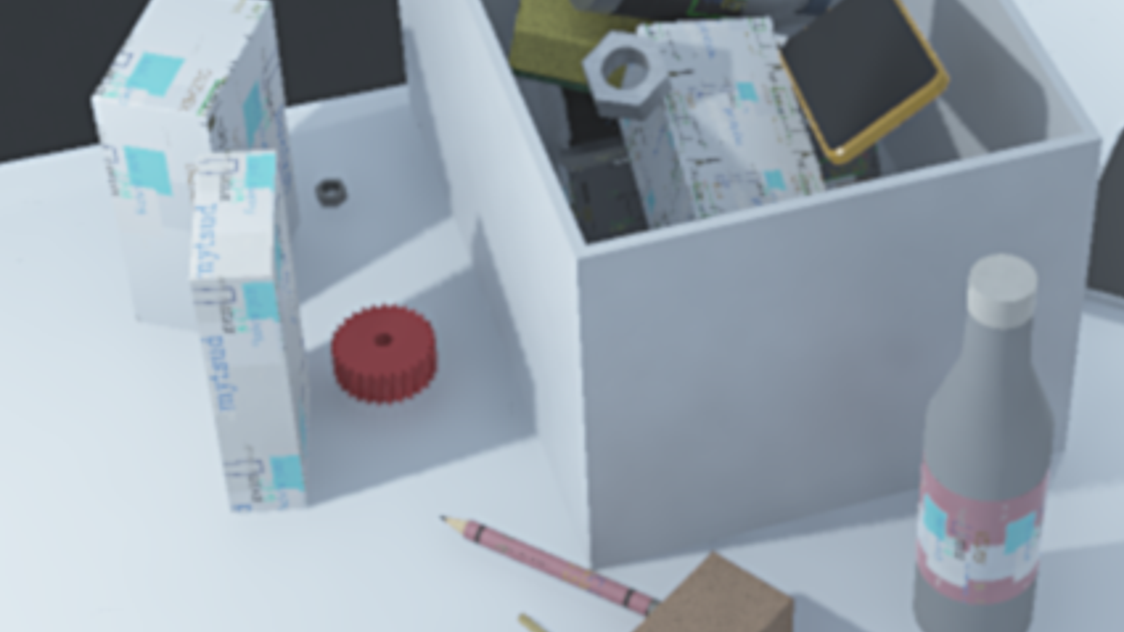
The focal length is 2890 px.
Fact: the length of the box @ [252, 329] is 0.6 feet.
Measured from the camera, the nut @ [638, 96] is 4.6 feet away.
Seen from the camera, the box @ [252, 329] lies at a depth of 4.4 feet.
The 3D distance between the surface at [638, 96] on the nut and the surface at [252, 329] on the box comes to 0.7 feet.
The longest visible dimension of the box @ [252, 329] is 0.6 feet.
